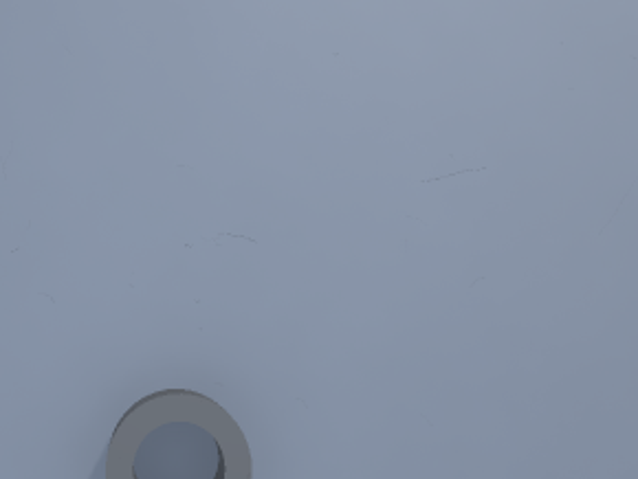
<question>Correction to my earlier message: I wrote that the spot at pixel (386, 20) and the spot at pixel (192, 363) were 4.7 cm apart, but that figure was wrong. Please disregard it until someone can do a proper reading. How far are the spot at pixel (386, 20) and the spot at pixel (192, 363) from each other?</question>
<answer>Roughly 16.2 cm.</answer>
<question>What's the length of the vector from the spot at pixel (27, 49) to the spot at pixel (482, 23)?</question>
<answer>Roughly 18.9 cm.</answer>
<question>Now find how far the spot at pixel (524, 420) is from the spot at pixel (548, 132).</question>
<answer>Roughly 11.6 cm.</answer>
